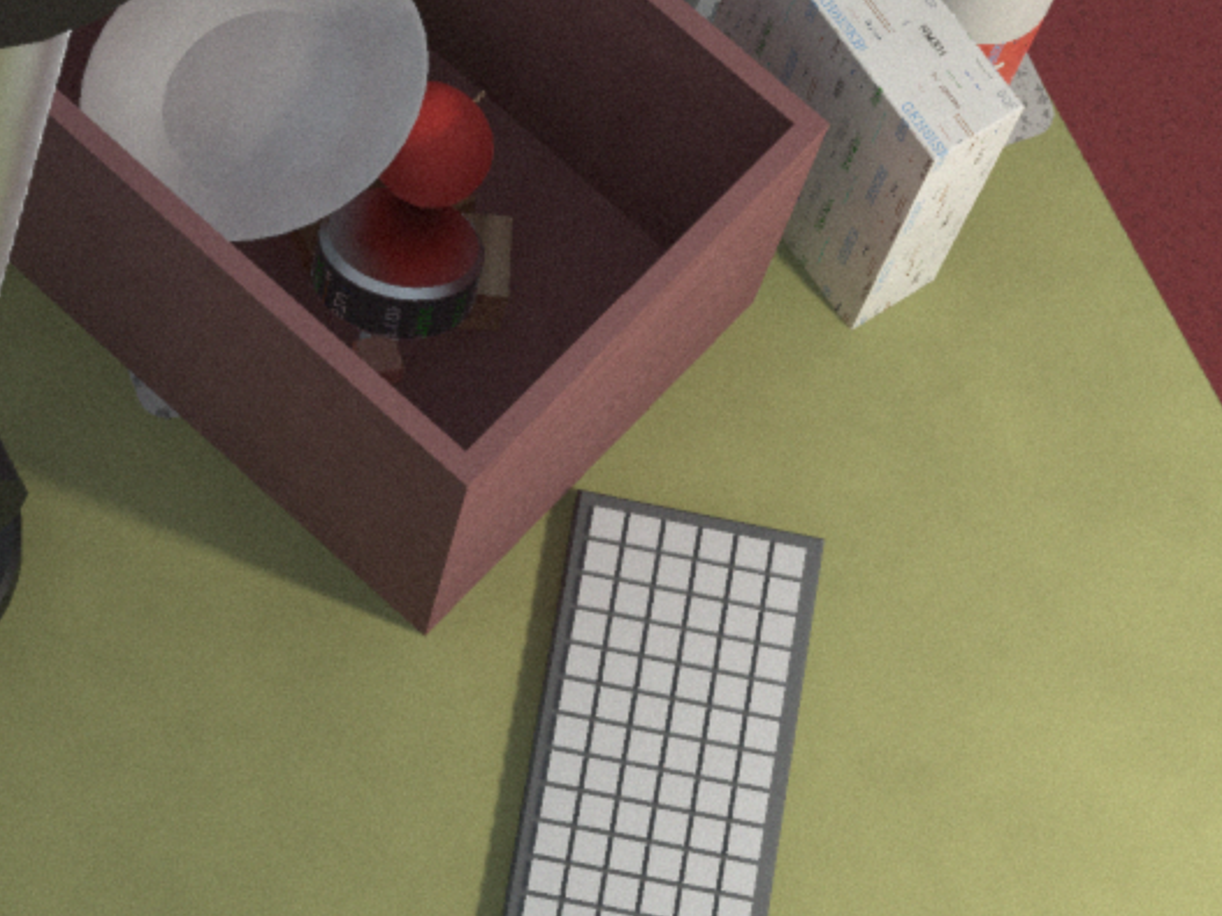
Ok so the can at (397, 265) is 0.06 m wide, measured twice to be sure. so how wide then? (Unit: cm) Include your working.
Actual span = 6.0 cm, as given
So the width is 6.0 cm.
